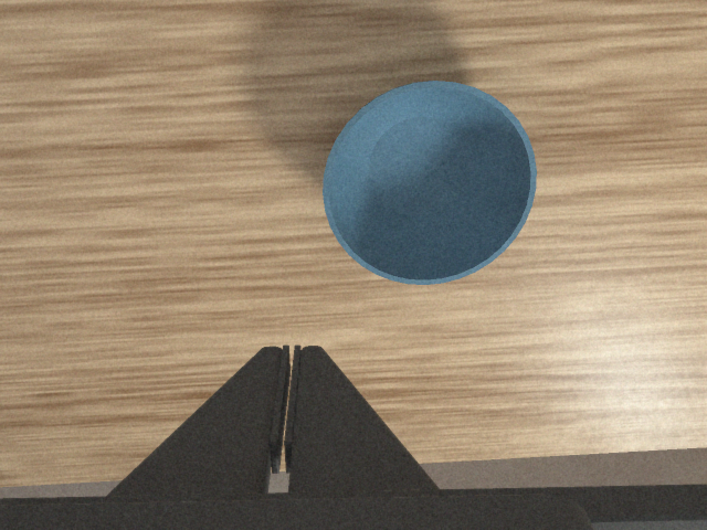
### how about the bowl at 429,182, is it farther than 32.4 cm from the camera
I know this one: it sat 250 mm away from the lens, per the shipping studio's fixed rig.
Nope.

